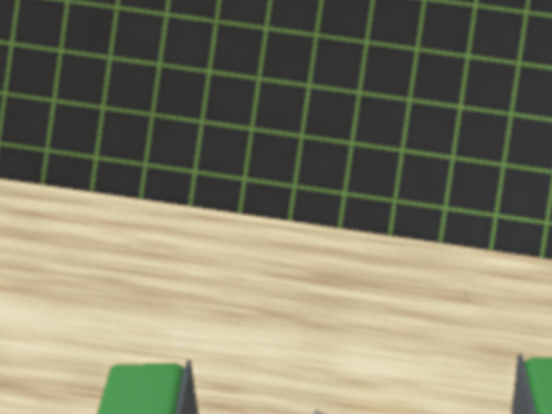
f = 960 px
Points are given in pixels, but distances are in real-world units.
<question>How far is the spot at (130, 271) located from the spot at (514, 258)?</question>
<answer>12.1 centimetres</answer>
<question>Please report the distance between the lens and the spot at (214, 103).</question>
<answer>103.3 centimetres</answer>
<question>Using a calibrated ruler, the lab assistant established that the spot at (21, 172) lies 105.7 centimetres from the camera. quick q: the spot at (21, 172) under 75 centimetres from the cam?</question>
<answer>no</answer>
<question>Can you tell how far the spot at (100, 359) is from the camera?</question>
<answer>30.9 centimetres</answer>
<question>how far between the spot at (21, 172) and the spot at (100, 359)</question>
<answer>78.3 centimetres</answer>
